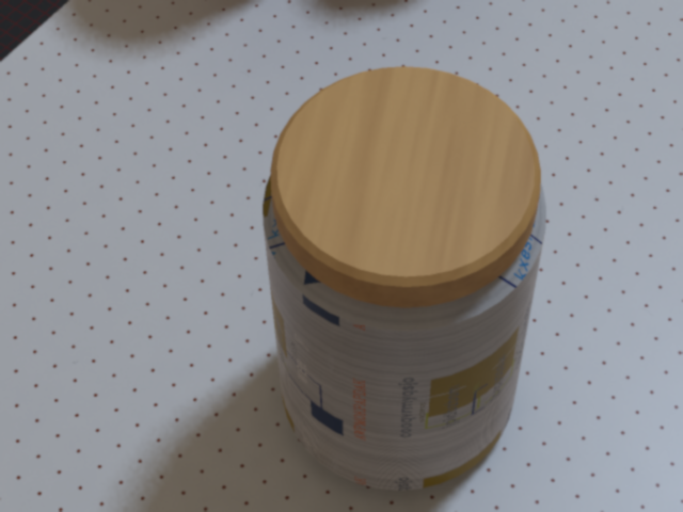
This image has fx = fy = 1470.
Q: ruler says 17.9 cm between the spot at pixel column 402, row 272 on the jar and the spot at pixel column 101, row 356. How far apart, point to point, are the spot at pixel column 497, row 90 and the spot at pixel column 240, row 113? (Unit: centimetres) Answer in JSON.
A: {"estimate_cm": 10.5}
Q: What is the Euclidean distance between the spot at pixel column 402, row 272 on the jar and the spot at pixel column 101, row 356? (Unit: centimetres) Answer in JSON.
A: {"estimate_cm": 17.9}
